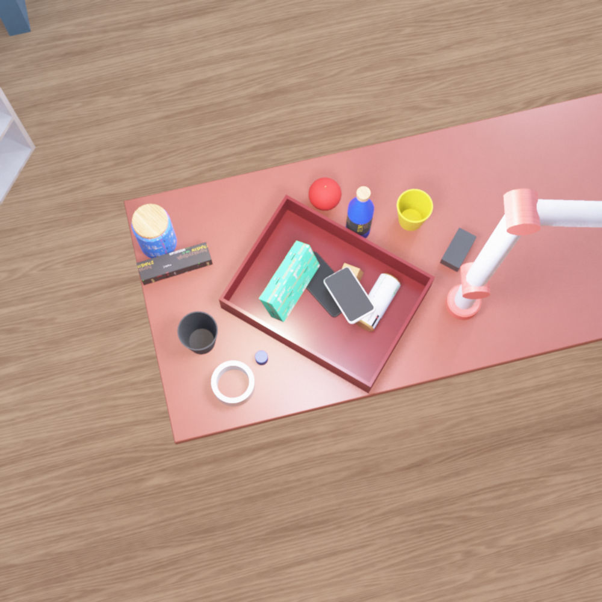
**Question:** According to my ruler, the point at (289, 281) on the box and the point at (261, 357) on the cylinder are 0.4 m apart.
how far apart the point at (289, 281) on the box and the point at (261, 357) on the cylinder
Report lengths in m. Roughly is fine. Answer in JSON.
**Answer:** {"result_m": 0.4}

